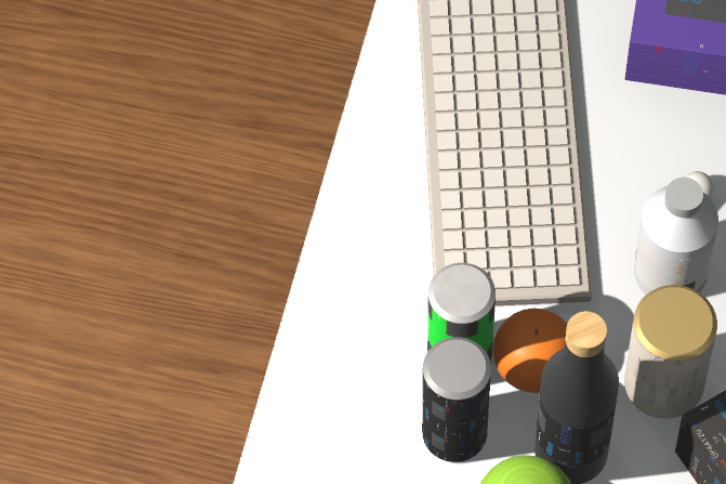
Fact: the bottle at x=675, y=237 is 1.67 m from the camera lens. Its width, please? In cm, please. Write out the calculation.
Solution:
Distance ≈ 167.0 cm (your figure)
Edges: (640, 231), (714, 243)
Span in the image = √((714 - 640)² + (243 - 231)²) = 75 px
Focal length ≈ 2880 px
Actual span = distance × span in the image / focal length = 167.0 × 75 / 2880 = 4.3 cm
